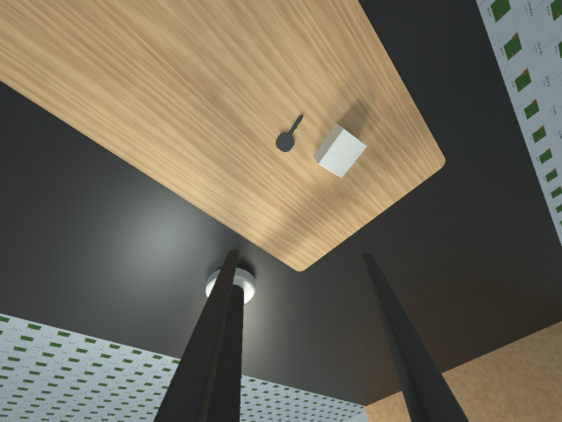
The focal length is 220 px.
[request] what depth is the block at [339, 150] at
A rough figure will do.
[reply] Approx. 27 cm.
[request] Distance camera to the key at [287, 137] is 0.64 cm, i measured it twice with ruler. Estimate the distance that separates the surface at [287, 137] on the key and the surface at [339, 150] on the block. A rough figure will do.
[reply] Approx. 7 cm.
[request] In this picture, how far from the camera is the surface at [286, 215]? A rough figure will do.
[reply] Approx. 35 cm.
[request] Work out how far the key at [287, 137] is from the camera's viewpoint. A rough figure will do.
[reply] That 0.64 cm doesn't fit this picture. I'd estimate 28 cm.
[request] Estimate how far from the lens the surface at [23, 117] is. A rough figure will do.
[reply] Approx. 24 cm.
